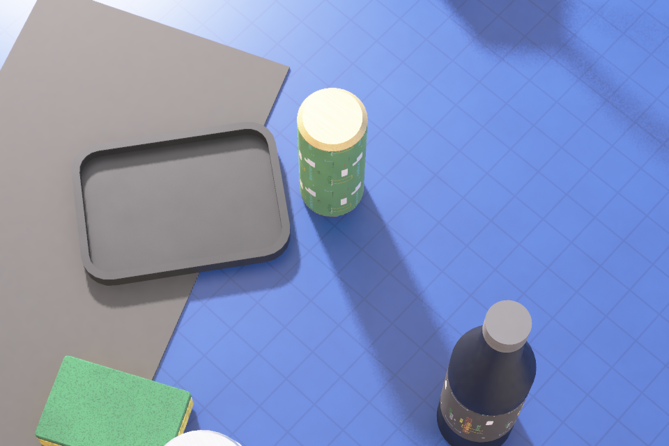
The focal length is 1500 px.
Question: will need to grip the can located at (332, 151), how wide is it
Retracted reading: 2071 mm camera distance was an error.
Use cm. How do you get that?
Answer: Depth ≈ 114.2 cm
Edge pixels: (298, 152), (365, 152)
Span in pixels = 365 − 298 = 67 px
Physical span = depth × span in pixels ÷ focal length = 114.2 × 67 ÷ 1500 = 5.1 cm
